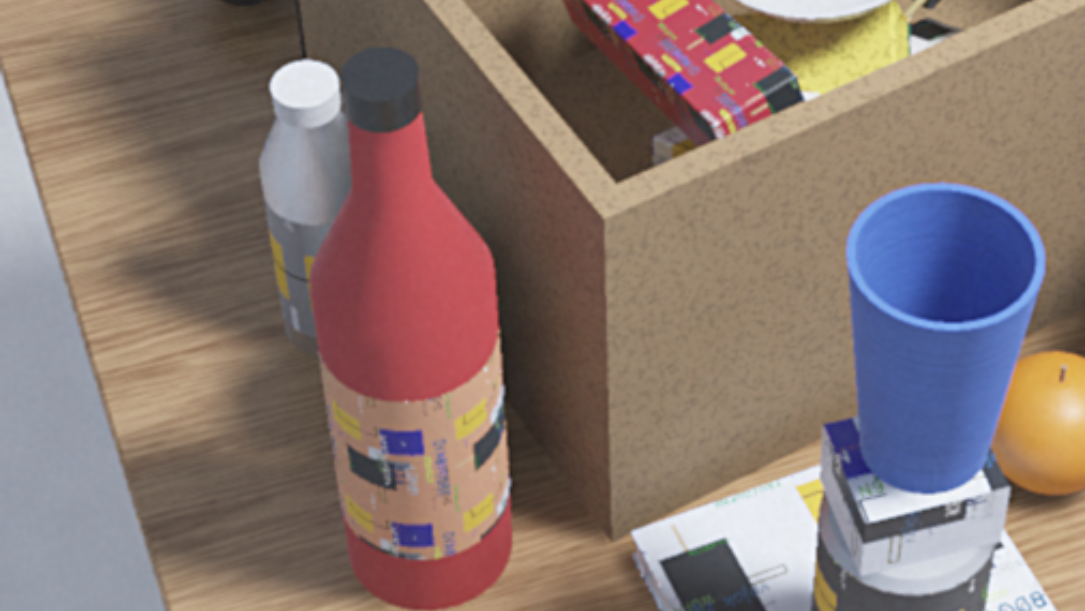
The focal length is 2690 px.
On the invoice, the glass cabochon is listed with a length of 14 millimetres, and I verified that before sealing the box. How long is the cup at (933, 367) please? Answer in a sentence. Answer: The true length of the cup at (933, 367), not its pixel size, is 125 millimetres.
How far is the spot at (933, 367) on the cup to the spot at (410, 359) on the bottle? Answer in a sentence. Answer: The distance from the spot at (933, 367) on the cup to the spot at (410, 359) on the bottle is 226 millimetres.
